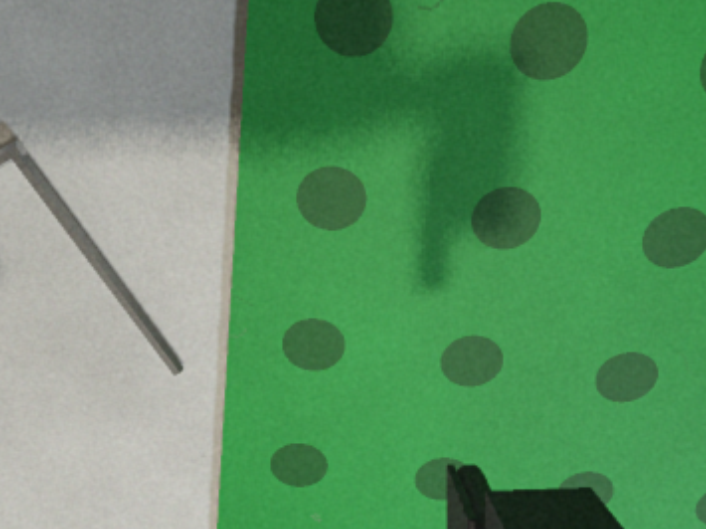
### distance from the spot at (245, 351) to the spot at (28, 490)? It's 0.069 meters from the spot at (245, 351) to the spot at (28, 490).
0.069 meters

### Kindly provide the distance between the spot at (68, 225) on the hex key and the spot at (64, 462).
roughly 0.064 meters

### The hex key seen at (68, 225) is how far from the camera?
roughly 0.161 meters

